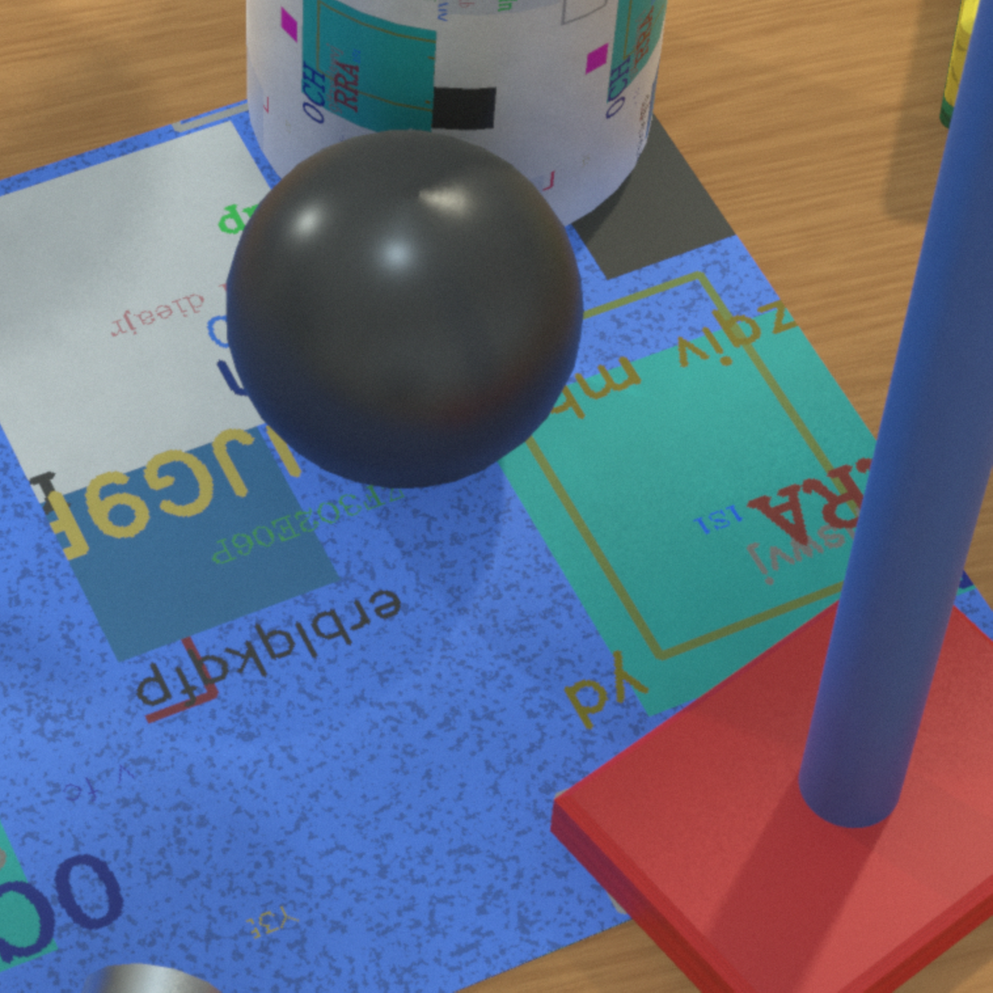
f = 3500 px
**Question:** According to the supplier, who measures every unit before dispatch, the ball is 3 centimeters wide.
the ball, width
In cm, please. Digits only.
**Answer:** 3

